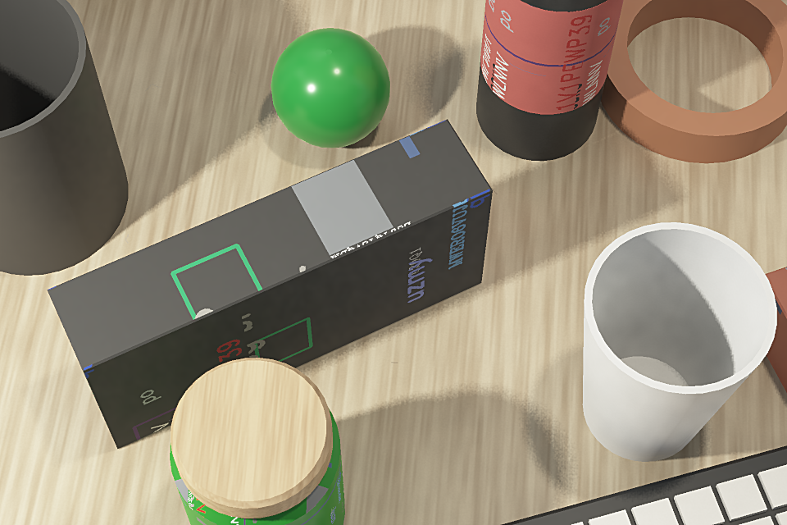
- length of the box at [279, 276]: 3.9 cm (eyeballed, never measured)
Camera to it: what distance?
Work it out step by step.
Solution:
Actual size ≈ 18.0 cm
Edge pixels: (82, 369), (490, 187)
Size in pixels = √((490 - 82)² + (369 - 187)²) = 447 px
Focal length ≈ 1460 px
Depth = focal length · actual size / size in pixels = 1460 · 18.0 / 447 = 58.8 cm
